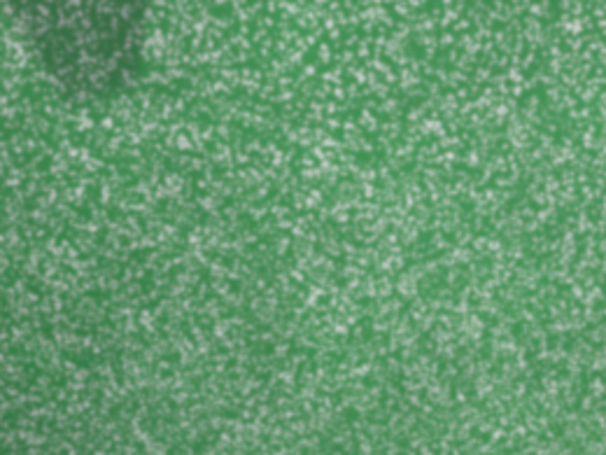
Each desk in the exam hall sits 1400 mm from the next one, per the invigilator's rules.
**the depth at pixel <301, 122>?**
about 328 mm

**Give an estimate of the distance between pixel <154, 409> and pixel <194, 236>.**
about 118 mm

